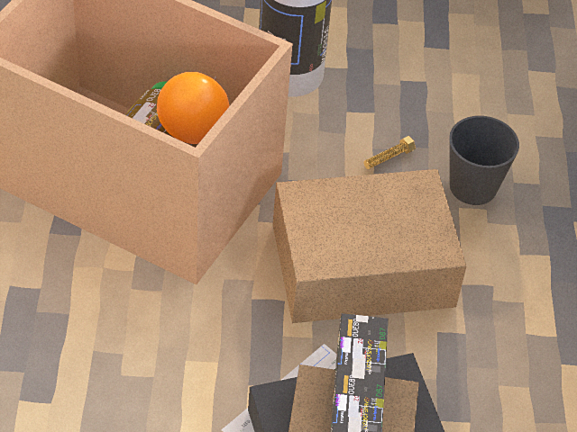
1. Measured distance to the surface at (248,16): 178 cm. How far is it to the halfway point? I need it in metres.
0.89 meters
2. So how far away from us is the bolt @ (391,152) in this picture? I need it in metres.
1.63 meters
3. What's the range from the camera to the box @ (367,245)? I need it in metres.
1.47 meters
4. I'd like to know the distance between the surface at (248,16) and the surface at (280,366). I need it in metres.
0.51 meters
